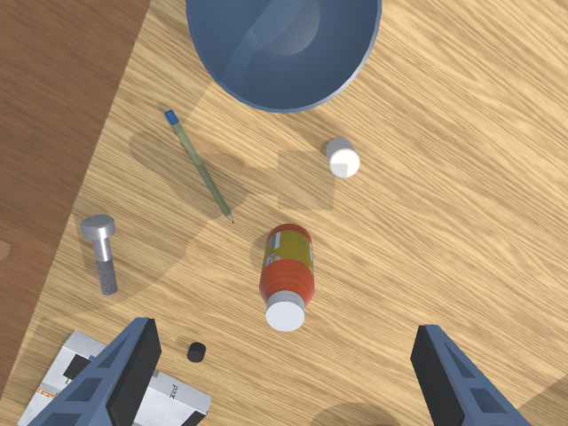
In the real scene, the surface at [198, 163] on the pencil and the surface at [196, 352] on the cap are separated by 240mm, point to point.
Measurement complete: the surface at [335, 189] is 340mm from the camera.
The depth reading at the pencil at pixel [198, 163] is 326mm.
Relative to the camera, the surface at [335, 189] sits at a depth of 340mm.
